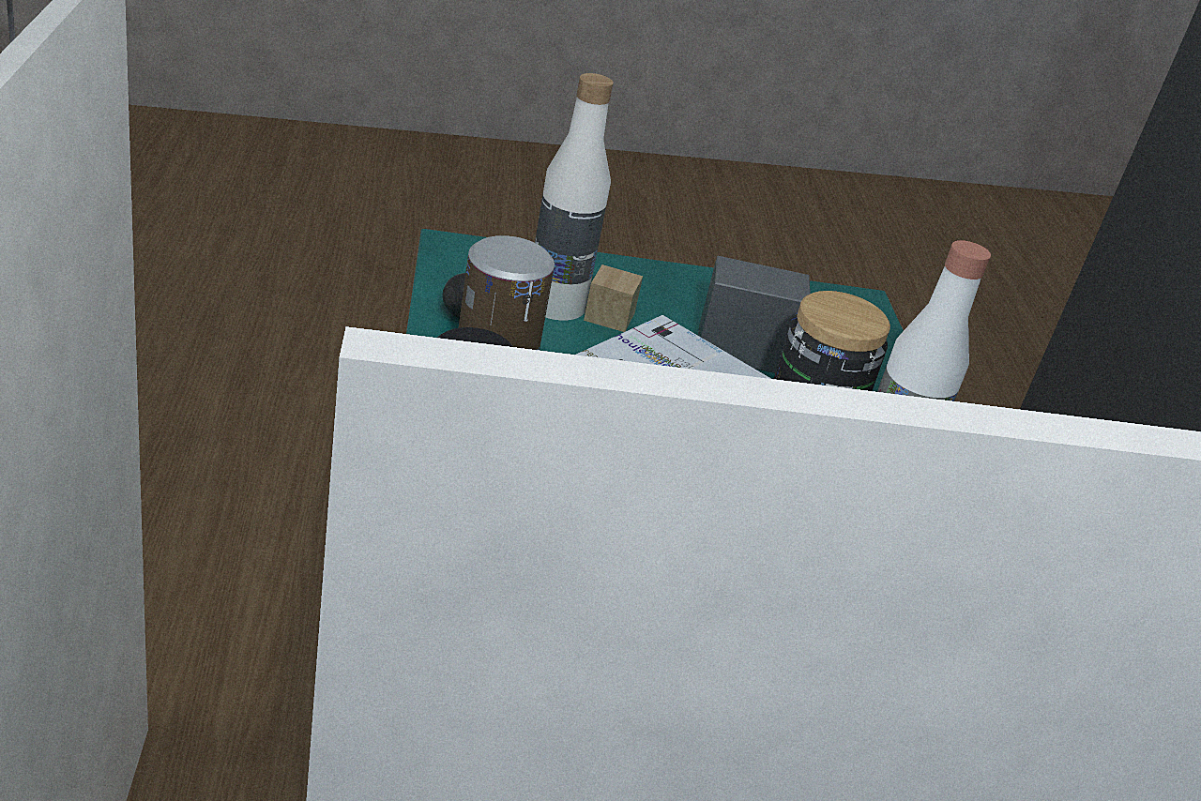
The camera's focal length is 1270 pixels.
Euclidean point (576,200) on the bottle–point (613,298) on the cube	108 millimeters
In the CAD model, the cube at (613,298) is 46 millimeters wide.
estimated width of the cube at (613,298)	46 millimeters
